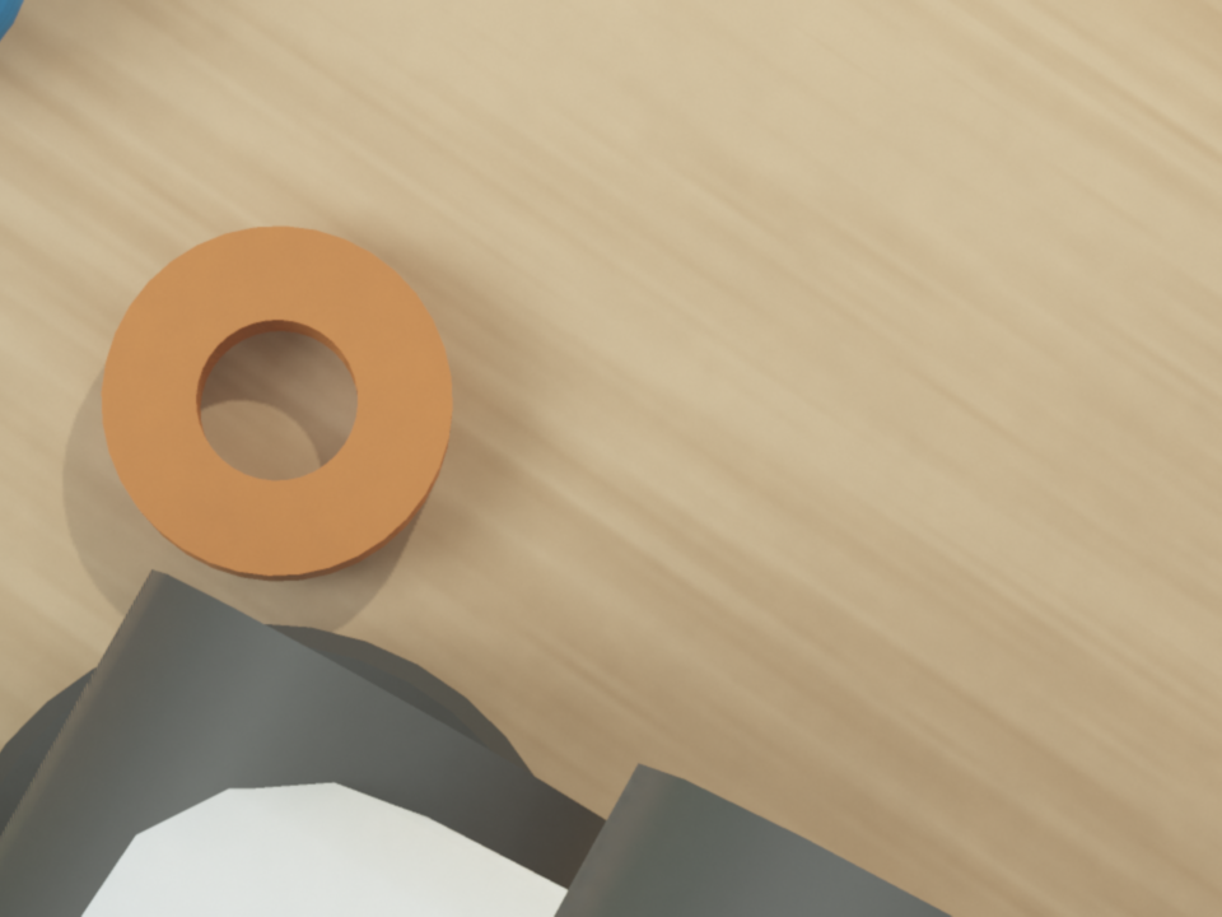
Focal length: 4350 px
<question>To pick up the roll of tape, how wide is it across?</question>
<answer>7 centimetres</answer>
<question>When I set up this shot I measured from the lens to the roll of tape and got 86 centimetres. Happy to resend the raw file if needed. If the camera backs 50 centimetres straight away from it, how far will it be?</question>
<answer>136 centimetres</answer>
